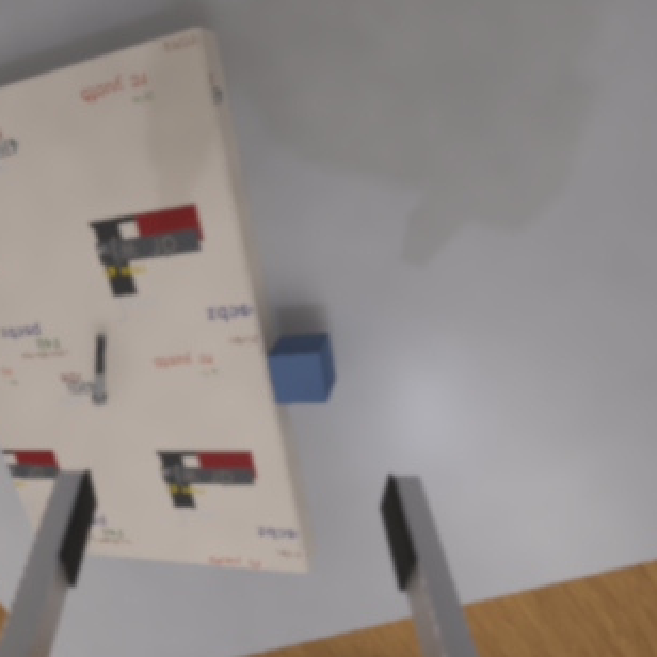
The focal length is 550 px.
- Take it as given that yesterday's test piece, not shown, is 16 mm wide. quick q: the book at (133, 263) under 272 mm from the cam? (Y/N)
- Y
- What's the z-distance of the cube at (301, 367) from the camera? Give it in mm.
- 201 mm
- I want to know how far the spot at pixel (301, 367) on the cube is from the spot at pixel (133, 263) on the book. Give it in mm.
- 76 mm
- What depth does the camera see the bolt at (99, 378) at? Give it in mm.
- 219 mm
